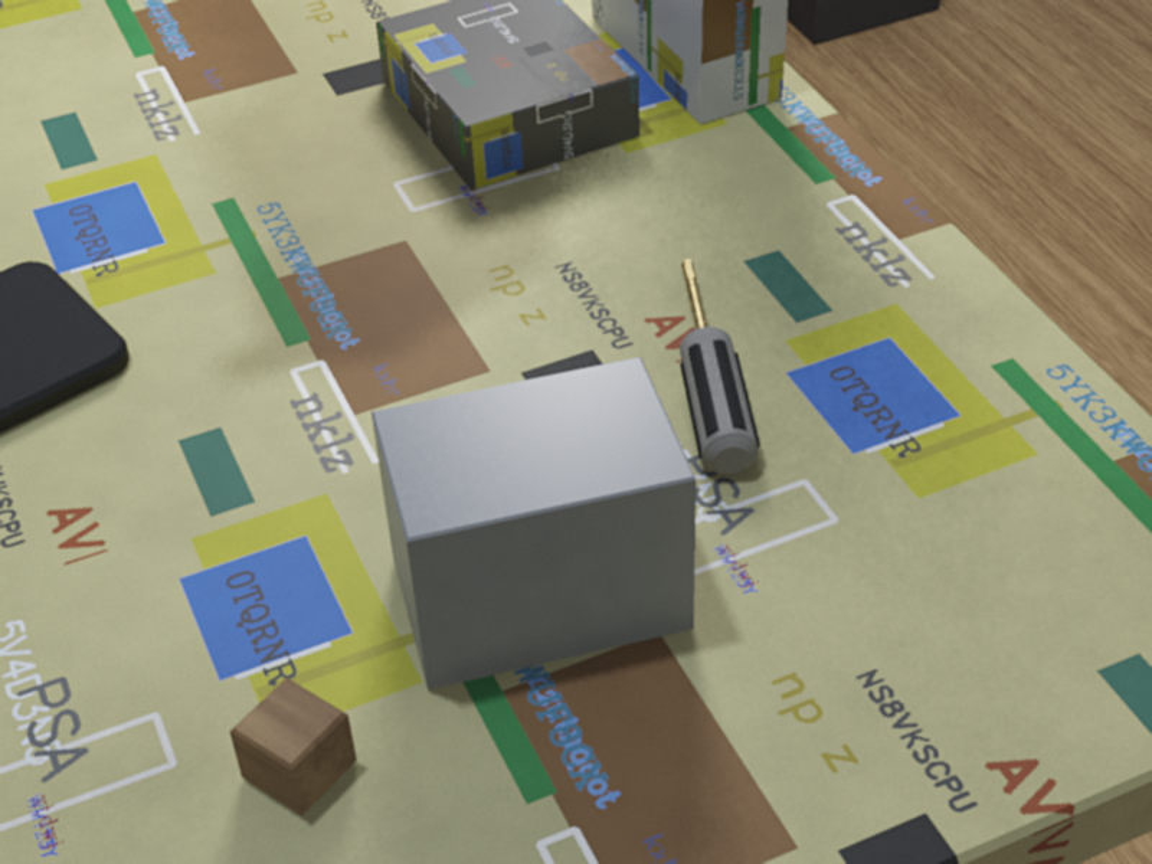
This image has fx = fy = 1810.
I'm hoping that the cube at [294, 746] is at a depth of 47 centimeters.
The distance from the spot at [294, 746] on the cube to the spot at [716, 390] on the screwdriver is 17 centimeters.
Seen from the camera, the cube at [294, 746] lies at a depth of 45 centimeters.
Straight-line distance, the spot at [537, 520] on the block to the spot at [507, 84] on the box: 25 centimeters.
